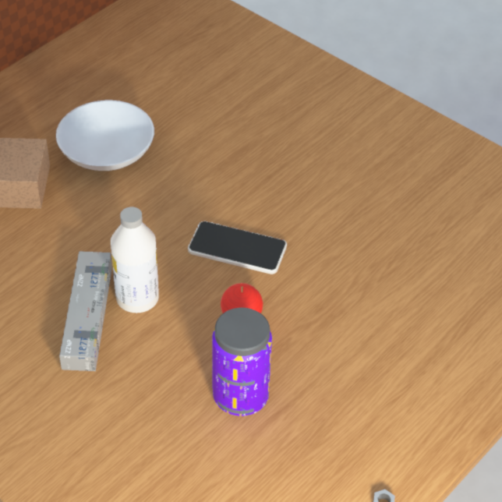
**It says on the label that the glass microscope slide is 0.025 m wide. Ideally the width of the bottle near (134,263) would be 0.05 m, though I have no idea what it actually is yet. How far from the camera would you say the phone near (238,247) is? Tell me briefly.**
About 1.79 m from the camera.

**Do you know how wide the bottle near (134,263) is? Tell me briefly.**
Around 0.06 m, I'd say.

